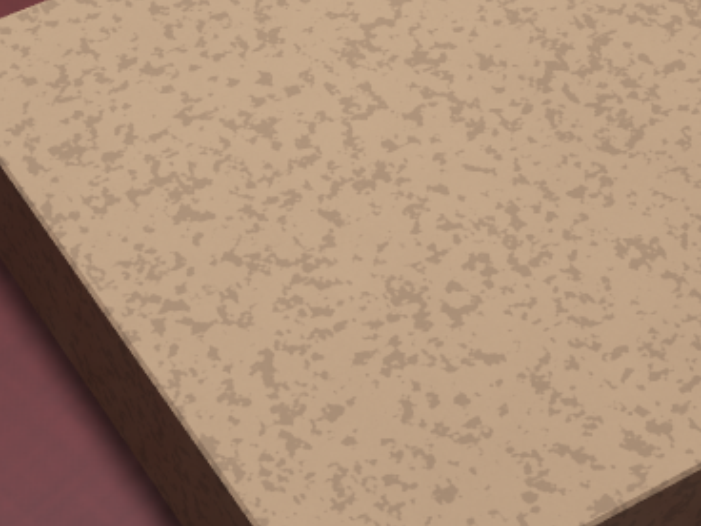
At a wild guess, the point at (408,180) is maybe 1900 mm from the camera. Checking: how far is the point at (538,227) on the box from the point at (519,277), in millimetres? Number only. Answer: 13
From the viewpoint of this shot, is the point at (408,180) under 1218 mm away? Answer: Yes.
